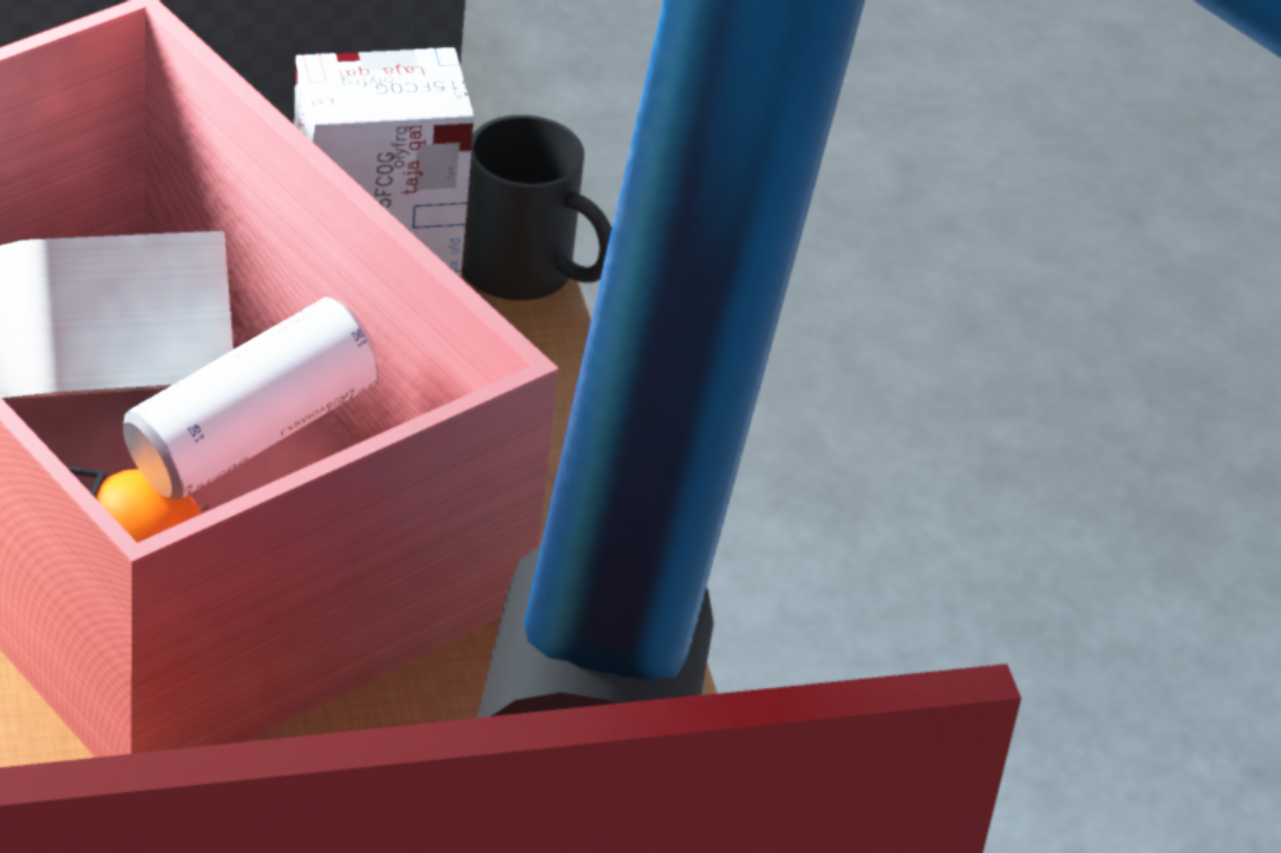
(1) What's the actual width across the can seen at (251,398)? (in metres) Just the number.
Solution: 0.05
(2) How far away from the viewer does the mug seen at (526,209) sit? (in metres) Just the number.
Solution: 2.14
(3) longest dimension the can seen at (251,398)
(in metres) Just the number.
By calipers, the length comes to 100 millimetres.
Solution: 0.1
